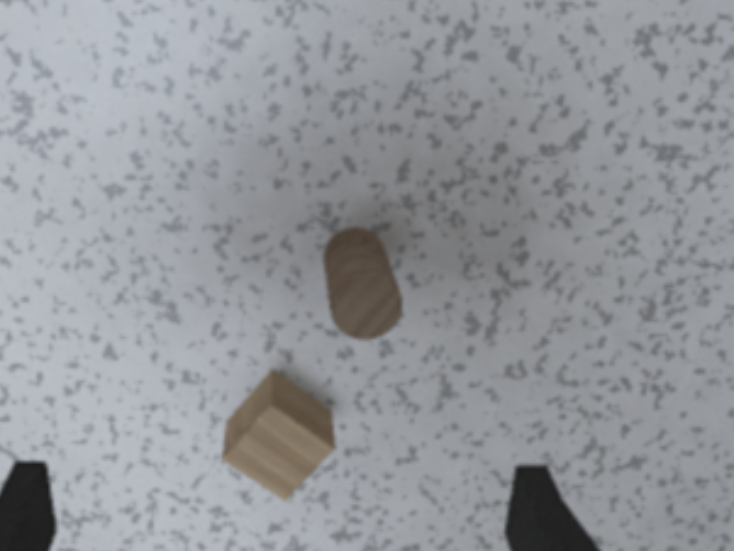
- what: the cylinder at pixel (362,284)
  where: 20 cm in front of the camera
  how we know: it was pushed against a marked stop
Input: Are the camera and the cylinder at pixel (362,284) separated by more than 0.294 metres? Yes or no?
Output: No
